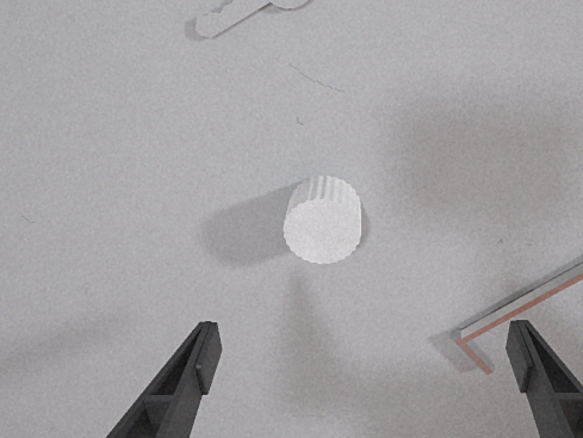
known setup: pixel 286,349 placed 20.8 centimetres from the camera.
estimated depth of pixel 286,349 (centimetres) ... 20.8
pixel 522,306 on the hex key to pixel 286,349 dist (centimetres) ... 9.4
